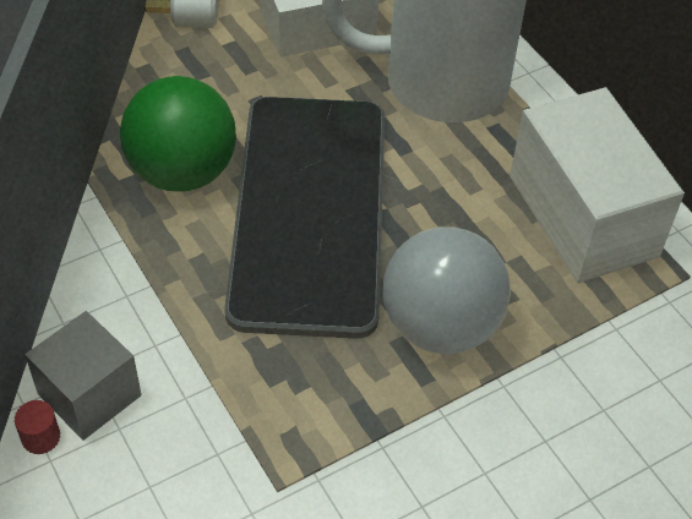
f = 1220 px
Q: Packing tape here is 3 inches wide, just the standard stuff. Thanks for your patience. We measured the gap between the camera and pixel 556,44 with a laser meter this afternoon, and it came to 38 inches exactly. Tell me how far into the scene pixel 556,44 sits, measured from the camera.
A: That's given as 38 inches.
